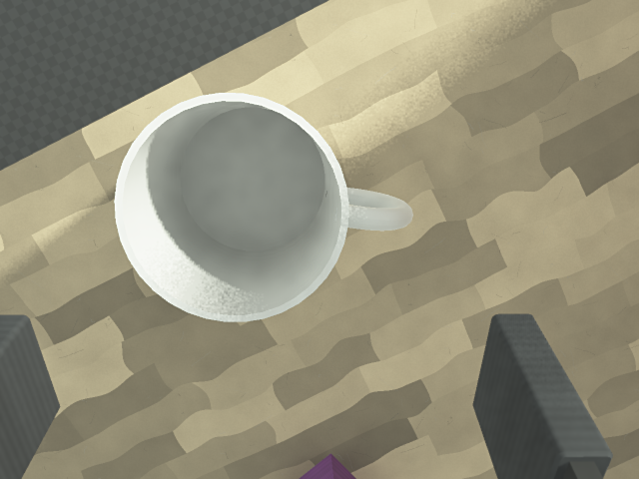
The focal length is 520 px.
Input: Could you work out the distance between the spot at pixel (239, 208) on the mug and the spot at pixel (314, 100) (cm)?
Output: 8 cm
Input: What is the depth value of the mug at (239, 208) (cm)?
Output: 31 cm
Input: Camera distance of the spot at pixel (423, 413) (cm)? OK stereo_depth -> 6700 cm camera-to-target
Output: About 35 cm, going by the photo. Is 6700 cm a typo?
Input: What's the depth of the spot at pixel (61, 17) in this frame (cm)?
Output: 87 cm
